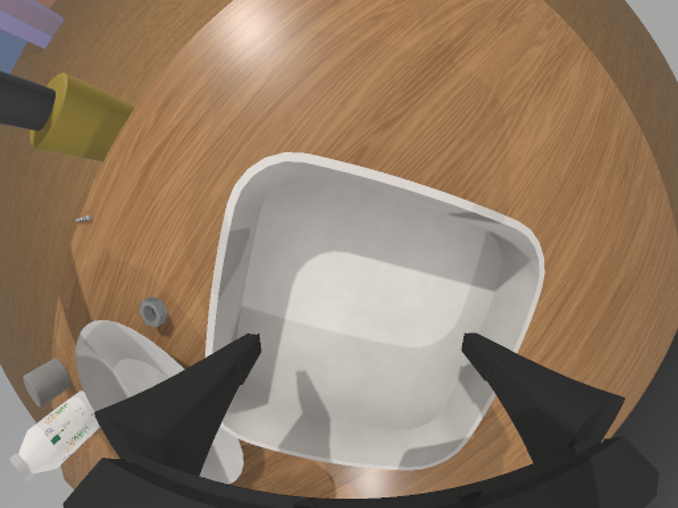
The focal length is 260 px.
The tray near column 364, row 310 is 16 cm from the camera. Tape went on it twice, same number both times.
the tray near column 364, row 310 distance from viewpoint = 16 cm.
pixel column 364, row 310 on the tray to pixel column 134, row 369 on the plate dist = 21 cm.
